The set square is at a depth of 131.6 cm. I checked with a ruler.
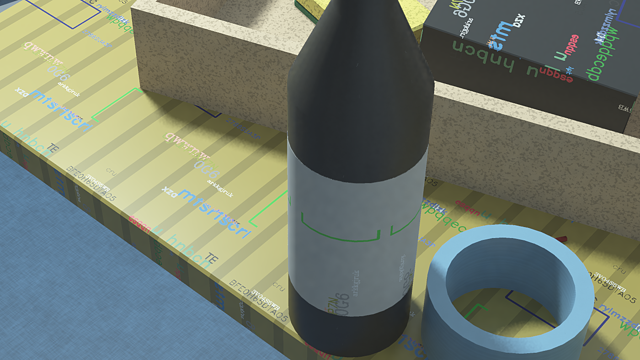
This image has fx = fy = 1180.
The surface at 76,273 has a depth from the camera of 197.4 cm.
